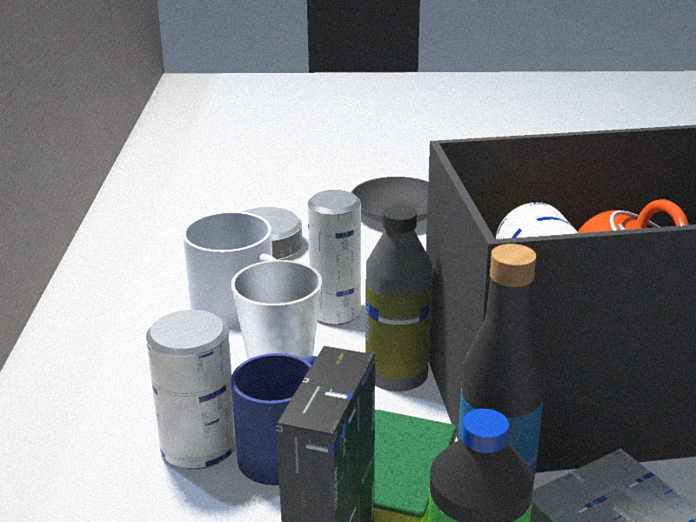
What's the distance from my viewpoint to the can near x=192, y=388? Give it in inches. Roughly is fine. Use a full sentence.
Measured from the camera, the can near x=192, y=388 is 31 in away.

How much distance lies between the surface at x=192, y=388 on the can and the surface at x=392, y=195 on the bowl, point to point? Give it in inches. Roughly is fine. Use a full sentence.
As the crow flies, the surface at x=192, y=388 on the can to the surface at x=392, y=195 on the bowl is 22 in.

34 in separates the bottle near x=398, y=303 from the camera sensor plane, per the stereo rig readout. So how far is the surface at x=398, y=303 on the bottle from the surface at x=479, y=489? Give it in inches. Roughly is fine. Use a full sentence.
Between the surface at x=398, y=303 on the bottle and the surface at x=479, y=489, the distance is 10 in.

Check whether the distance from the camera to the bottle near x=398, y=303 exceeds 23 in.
Yes

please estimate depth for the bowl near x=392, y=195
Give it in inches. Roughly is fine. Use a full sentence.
The bowl near x=392, y=195 has a depth from the camera of 50 in.

